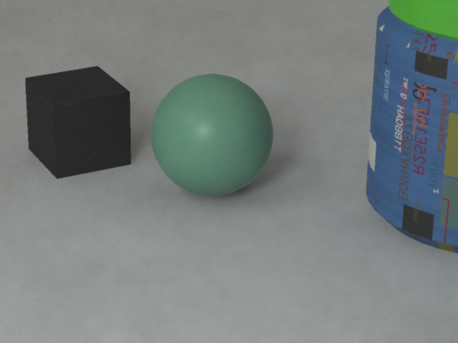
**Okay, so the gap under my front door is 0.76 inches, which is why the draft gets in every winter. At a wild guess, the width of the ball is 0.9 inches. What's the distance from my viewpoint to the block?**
21.2 inches.

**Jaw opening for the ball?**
1.9 inches.

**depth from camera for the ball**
19.6 inches.

